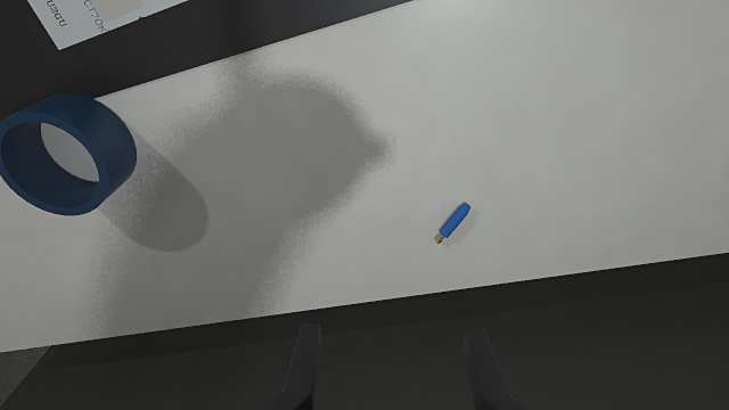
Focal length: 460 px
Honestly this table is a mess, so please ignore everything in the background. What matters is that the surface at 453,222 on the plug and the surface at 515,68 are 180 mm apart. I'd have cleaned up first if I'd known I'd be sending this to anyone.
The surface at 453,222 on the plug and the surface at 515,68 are 180 mm apart.
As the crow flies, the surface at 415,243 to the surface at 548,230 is 159 mm.
